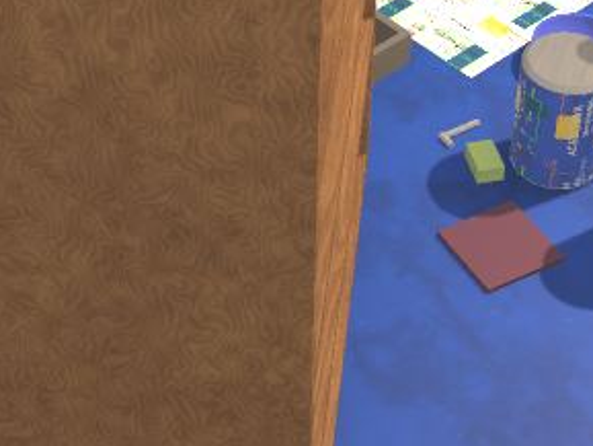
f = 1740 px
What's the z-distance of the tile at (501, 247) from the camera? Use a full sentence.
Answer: The camera sees the tile at (501, 247) at a depth of 136.4 cm.
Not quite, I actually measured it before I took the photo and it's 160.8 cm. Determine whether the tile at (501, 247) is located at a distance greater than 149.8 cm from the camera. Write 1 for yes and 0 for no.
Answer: 1
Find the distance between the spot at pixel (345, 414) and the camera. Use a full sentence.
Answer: The distance from the camera to the spot at pixel (345, 414) is 147.8 cm.
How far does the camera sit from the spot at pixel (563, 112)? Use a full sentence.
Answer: The spot at pixel (563, 112) is at a depth of 159.3 cm.
